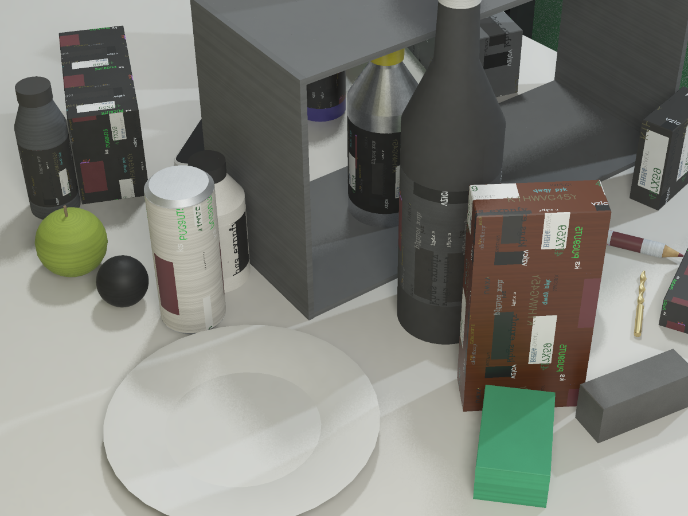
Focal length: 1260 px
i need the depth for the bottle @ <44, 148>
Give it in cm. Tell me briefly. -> About 108.9 centimetres.
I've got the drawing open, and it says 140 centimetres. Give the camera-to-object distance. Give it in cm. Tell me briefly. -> 140 centimetres.
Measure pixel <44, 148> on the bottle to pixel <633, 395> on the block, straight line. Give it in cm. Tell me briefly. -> Straight line: 68.9 centimetres.
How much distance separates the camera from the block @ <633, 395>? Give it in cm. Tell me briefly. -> Depth: 116.8 centimetres.
